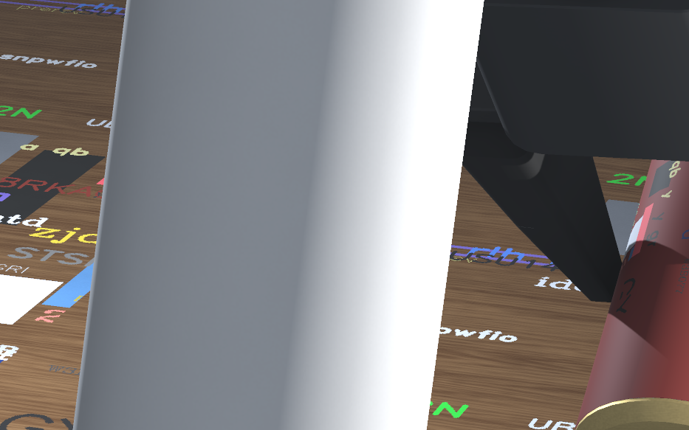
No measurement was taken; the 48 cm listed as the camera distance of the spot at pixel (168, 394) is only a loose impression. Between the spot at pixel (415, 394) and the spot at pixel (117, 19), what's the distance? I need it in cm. The direct distance between the spot at pixel (415, 394) and the spot at pixel (117, 19) works out to 129.7 cm.
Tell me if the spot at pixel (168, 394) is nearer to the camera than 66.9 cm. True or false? False
